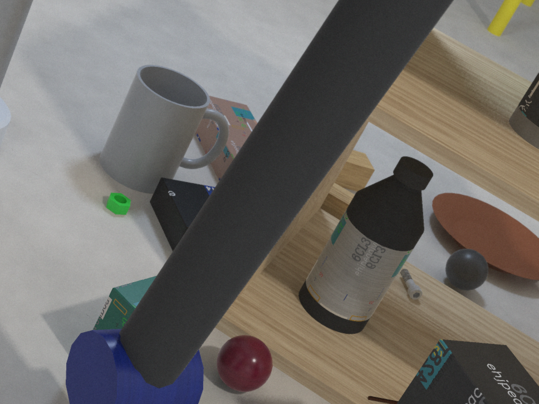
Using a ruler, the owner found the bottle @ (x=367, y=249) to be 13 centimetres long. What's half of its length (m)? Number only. 0.065
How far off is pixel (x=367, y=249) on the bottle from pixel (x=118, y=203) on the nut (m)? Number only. 0.18
